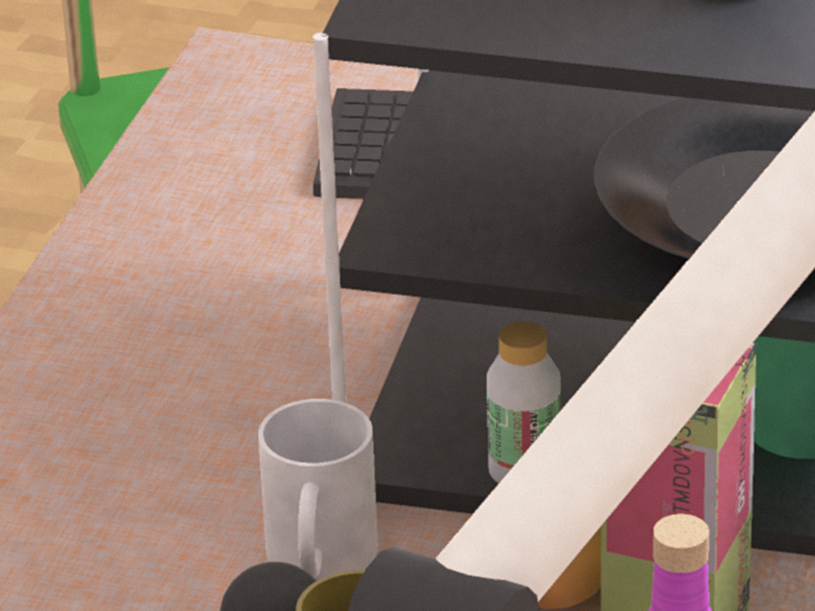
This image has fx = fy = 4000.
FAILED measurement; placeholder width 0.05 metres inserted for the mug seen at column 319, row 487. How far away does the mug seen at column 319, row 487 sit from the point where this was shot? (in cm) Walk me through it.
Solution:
Physical span ≈ 6.9 cm
Edge pixels: (262, 492), (374, 487)
Span in the image = √((374 − 262)² + (492 − 487)²) = 112 px
Distance from the camera = focal length × physical span ÷ span in the image = 4000 × 6.9 ÷ 112 = 246.4 cm
